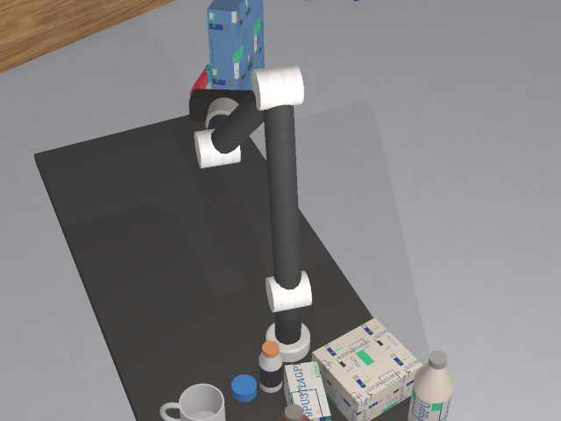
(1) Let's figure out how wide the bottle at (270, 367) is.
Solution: 0.04 m
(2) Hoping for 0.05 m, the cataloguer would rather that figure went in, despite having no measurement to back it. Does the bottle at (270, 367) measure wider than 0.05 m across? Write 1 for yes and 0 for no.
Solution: 0
